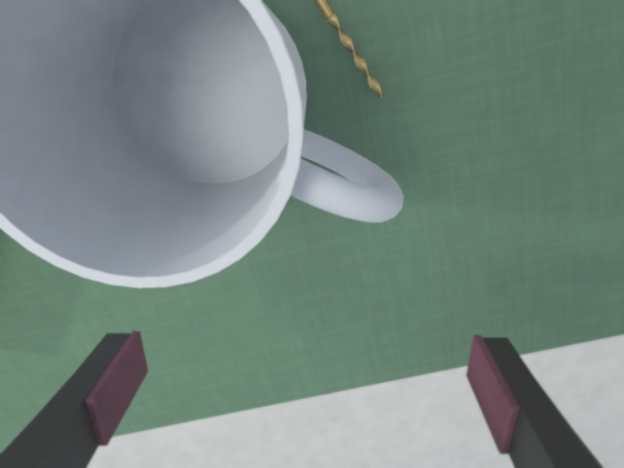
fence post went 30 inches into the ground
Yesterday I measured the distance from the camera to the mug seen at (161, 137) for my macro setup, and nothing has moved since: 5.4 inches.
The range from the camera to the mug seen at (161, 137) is 5.4 inches.
